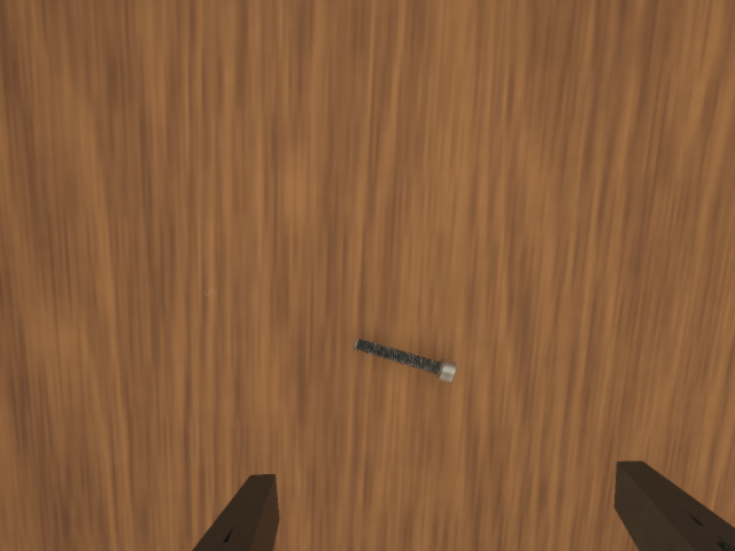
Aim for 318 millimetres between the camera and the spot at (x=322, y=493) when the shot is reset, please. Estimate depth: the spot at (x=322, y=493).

The spot at (x=322, y=493) sits about 180 millimetres away.

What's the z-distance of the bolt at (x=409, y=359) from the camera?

Depth: 166 millimetres.

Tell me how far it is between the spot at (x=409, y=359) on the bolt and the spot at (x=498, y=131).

Looks like 67 millimetres.

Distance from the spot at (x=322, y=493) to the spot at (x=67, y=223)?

107 millimetres or so.

